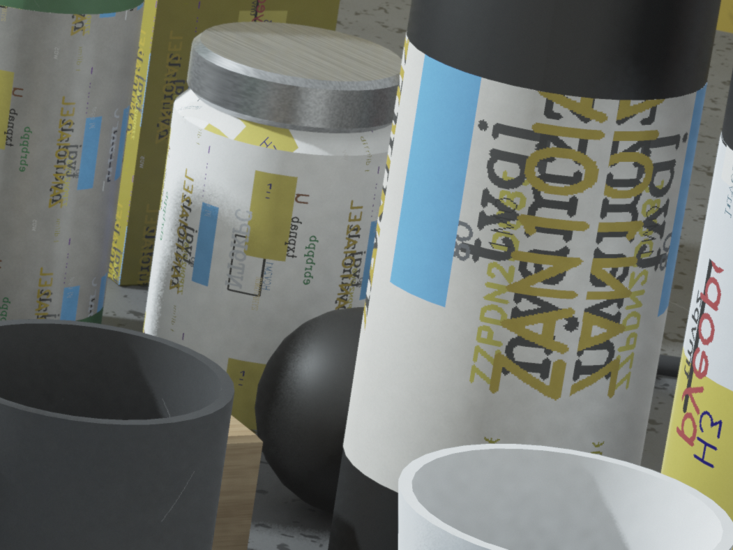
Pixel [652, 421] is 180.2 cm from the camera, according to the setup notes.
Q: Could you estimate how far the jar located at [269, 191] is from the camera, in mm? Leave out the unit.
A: 1668
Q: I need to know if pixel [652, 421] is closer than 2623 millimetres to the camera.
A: Yes.
